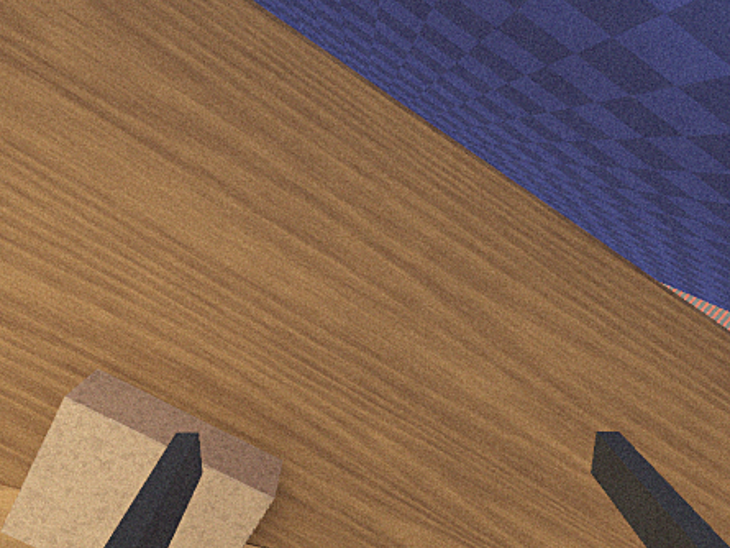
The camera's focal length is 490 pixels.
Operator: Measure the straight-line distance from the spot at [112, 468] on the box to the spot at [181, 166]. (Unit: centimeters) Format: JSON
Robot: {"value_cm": 12.2}
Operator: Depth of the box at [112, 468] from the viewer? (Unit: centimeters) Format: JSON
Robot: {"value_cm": 19}
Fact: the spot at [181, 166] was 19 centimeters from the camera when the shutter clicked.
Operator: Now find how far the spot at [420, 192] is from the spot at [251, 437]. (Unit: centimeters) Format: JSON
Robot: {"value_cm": 13.2}
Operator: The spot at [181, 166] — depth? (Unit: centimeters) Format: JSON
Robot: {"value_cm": 19}
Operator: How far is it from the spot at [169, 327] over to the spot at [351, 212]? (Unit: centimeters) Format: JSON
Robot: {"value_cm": 9.2}
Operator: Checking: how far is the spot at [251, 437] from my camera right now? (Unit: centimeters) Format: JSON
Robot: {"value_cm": 21.9}
